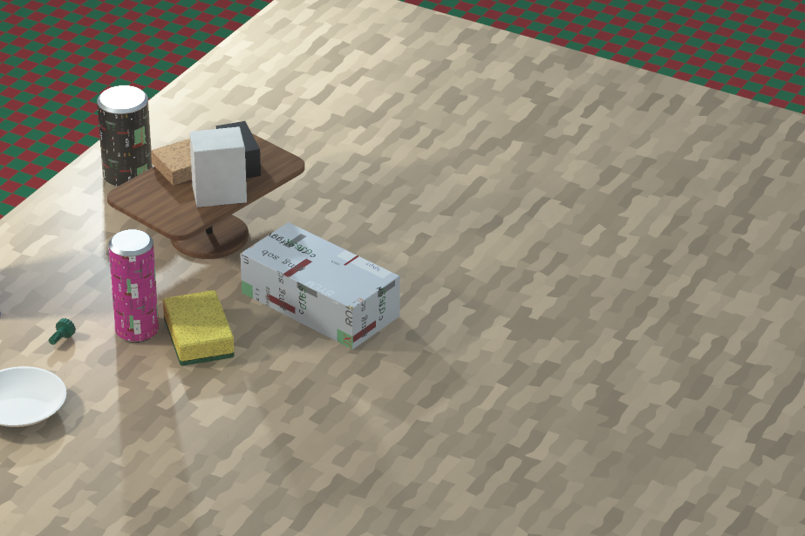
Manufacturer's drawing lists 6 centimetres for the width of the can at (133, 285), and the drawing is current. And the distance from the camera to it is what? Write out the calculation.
Actual span = 6.0 cm, as given
Edge pixels: (111, 287), (155, 284)
Span in pixels = √((155 - 111)² + (287 - 284)²) = 44 px
Focal length ≈ 2540 px
Depth = focal length × actual span / span in pixels = 2540 × 6.0 / 44 = 346.4 cm
